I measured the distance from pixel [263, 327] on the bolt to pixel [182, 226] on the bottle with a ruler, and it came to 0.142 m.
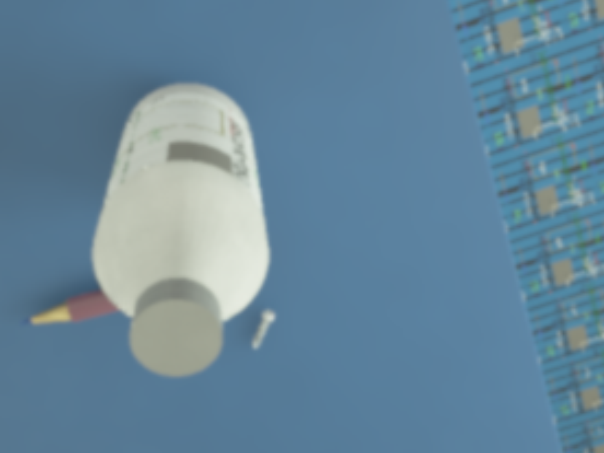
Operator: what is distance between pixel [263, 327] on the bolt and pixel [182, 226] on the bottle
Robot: 0.142 m.
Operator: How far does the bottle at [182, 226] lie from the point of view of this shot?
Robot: Around 0.195 m.
